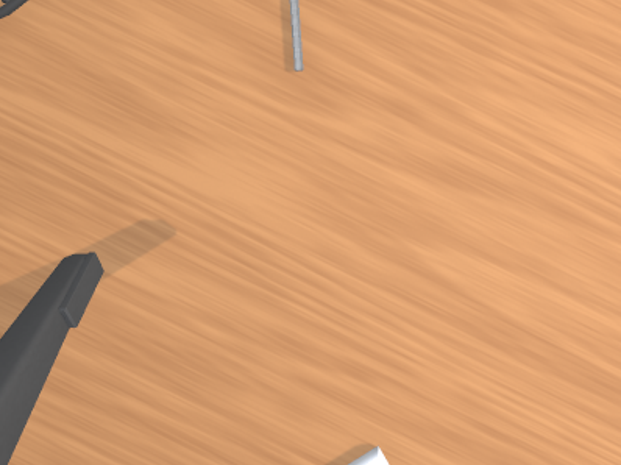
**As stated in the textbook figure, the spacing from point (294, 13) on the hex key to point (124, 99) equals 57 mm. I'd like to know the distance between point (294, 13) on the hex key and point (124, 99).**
57 mm

